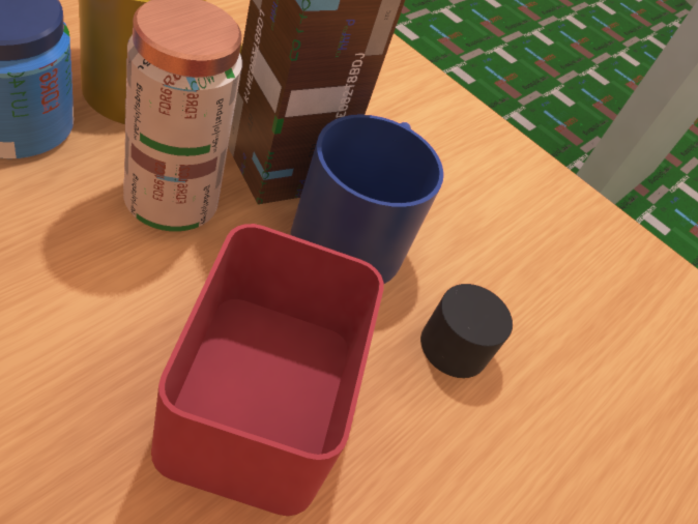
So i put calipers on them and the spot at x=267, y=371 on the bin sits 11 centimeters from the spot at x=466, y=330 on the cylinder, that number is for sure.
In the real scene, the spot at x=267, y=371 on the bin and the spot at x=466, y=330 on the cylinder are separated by 11 centimeters, point to point.
